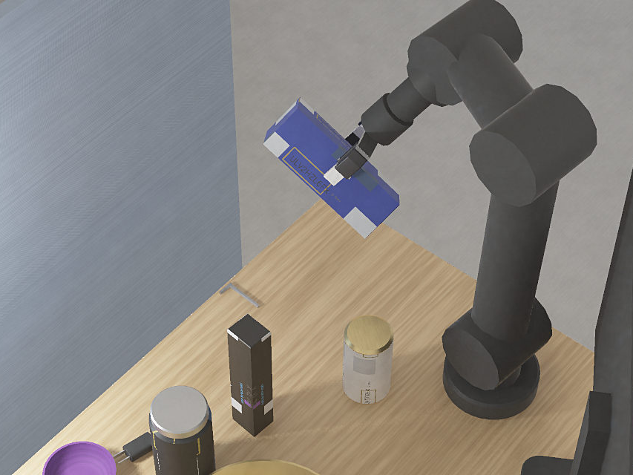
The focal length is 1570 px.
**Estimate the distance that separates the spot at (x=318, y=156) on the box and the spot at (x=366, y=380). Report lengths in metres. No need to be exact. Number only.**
0.3

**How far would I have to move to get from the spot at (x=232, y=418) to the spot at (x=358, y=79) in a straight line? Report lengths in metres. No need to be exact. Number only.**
1.5

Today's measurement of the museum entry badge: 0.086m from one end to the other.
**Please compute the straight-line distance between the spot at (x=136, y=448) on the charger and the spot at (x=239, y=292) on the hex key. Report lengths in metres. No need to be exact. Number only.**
0.3

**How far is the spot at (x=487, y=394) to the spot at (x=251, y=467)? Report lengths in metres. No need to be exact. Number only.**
0.3

